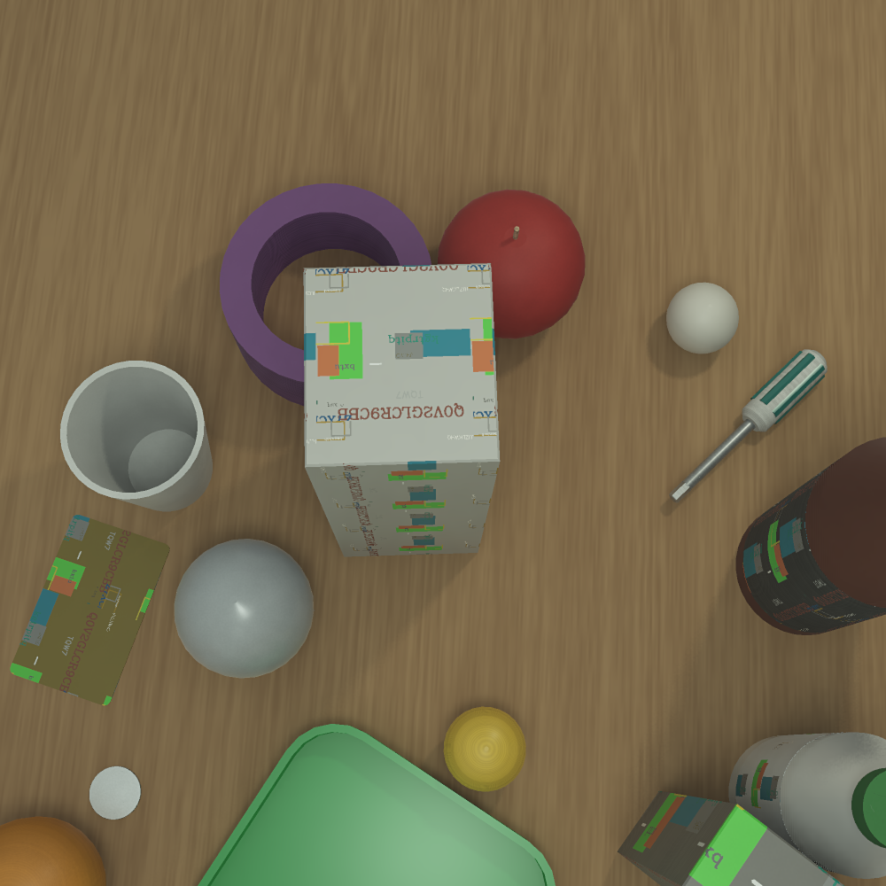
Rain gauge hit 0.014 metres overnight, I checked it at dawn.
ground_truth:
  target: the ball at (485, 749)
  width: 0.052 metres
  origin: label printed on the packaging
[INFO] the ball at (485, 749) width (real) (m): 0.052
